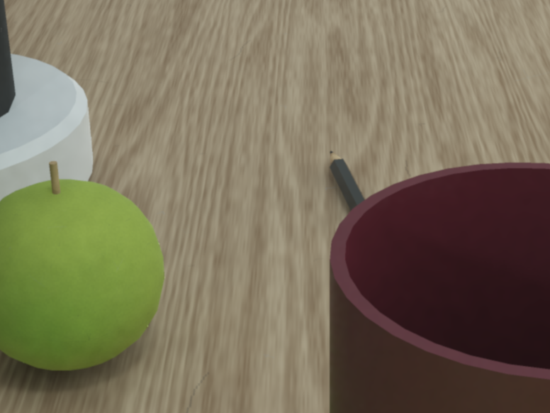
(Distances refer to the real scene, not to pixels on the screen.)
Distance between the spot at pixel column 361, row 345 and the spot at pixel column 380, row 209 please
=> About 4.6 centimeters.
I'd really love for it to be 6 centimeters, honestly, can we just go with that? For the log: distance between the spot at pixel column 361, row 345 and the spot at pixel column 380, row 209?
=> About 4.6 centimeters.
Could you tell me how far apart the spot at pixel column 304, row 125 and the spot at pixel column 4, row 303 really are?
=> About 23.1 centimeters.
